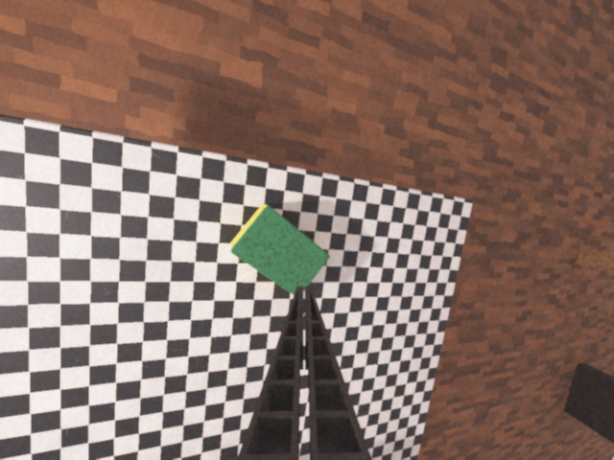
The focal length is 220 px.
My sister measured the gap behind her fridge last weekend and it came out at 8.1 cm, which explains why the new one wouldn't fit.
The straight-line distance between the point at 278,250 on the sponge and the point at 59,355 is 23.2 cm.
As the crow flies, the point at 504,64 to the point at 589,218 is 143.1 cm.
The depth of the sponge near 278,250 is 23 cm.
